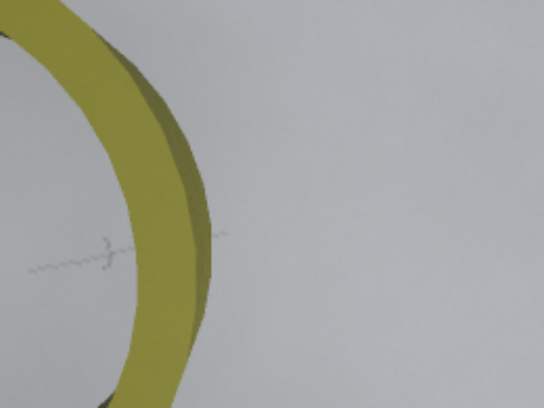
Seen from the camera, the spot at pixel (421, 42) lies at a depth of 18 centimeters.
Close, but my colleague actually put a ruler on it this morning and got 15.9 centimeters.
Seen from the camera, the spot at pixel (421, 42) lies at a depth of 15.9 centimeters.
